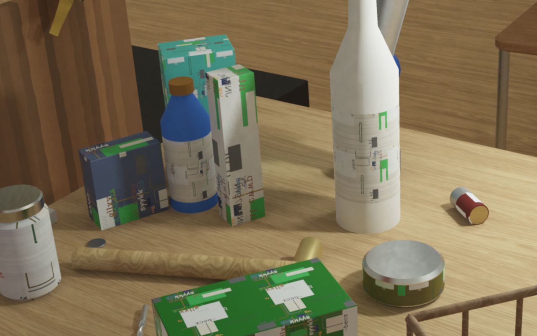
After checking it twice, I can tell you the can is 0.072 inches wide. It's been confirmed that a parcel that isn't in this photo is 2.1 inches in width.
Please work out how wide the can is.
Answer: Roughly 3.3 inches. The 0.072 inches figure must have the wrong number or unit.
